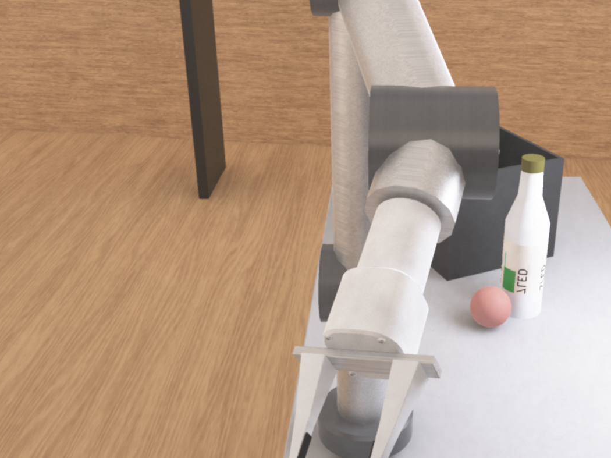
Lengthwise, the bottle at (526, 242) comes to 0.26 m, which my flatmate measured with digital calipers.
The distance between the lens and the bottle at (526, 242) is 1.167 m.
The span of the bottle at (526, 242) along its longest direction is 0.26 m.
